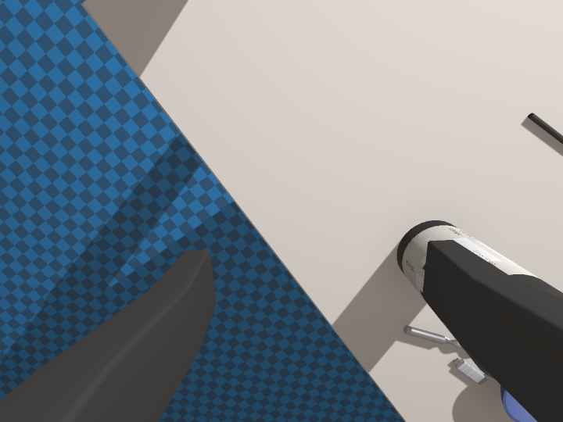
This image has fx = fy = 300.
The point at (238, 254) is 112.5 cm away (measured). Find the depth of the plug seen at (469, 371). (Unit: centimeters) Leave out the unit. 34.1
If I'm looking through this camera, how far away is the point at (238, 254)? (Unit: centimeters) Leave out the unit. 112.5
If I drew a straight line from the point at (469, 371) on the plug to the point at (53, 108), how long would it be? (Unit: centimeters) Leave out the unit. 124.3
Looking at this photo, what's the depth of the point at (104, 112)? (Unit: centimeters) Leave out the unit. 97.6
